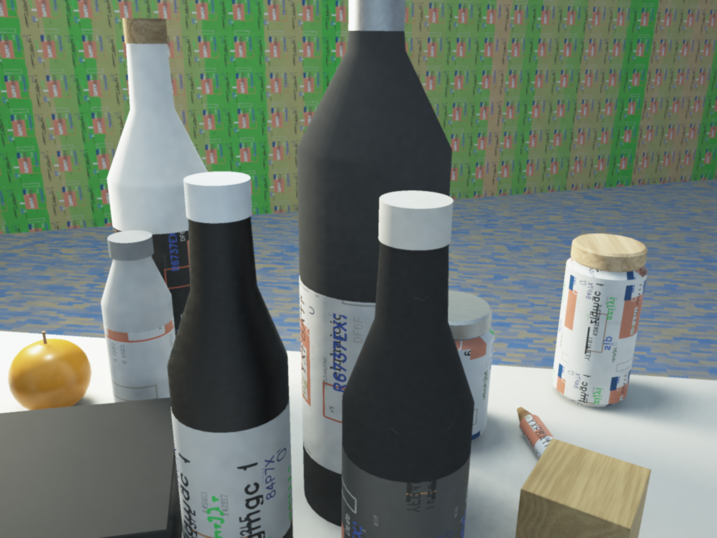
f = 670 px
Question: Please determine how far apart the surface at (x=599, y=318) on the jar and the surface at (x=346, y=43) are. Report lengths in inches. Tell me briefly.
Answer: Somewhere around 122.8 in.

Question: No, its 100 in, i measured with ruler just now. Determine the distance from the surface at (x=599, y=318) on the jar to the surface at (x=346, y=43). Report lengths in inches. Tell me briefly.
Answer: Straight line: 100 in.

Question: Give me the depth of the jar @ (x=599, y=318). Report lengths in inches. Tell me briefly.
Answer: The depth is 16.9 in.

